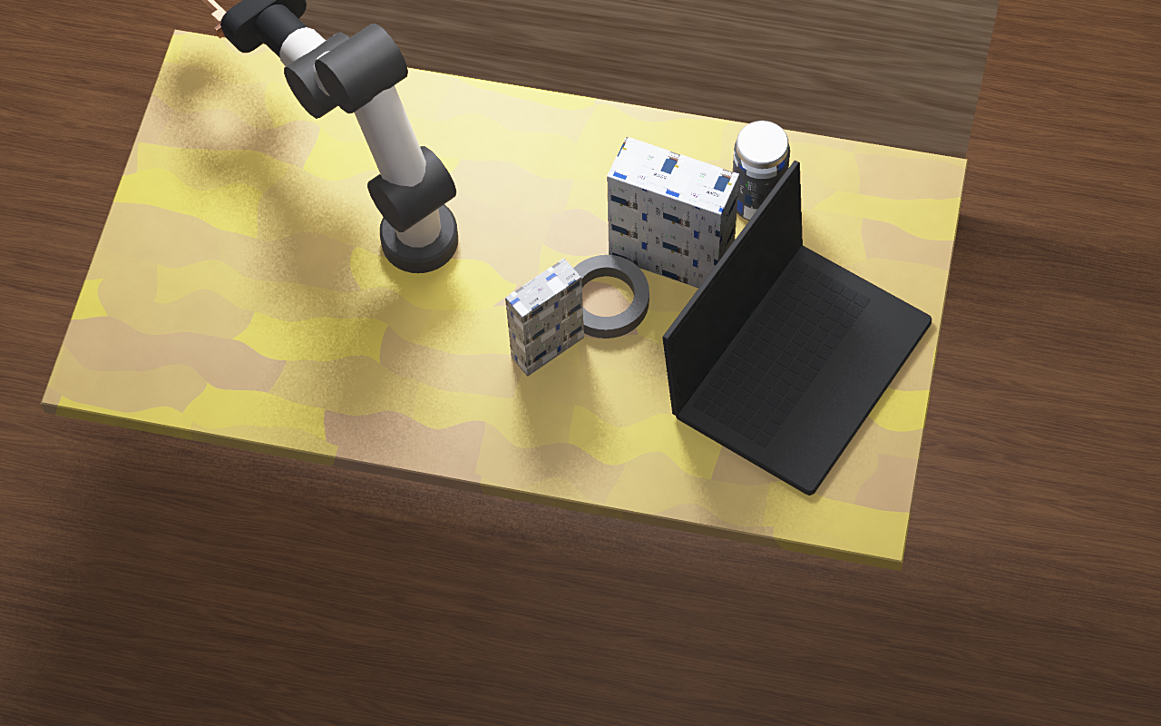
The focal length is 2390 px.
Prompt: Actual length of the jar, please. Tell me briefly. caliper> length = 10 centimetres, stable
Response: It's 10 centimetres long.

